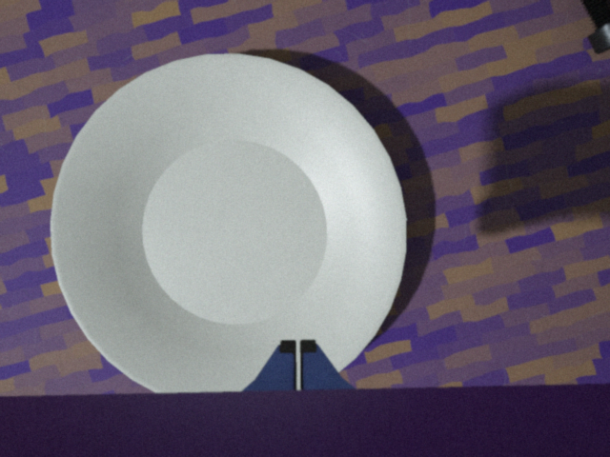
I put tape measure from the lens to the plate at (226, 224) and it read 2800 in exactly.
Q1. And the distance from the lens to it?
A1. About 9.3 in, going by the photo. Is 2800 in a typo?

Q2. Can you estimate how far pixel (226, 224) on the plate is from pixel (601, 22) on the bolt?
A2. The distance is about 8.8 in.

